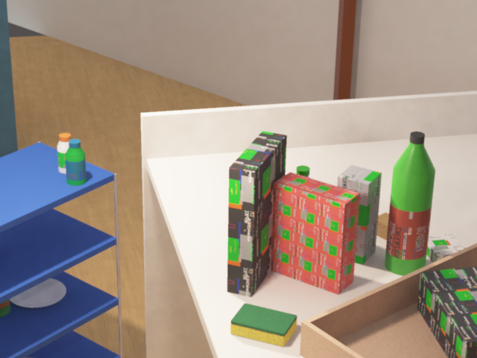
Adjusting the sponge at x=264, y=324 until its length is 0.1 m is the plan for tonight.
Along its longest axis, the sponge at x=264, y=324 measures 0.12 m.
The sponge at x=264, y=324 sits 2.3 m from the camera.
